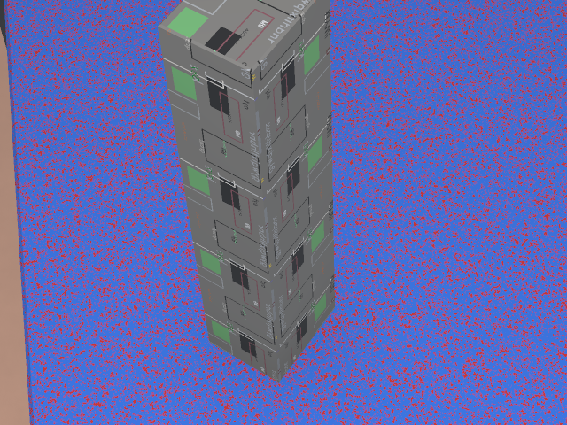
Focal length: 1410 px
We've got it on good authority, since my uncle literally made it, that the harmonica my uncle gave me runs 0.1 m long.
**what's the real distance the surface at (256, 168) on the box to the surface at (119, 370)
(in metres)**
About 0.166 m apart.

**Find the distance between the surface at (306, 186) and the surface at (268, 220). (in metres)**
It's about 0.025 m.

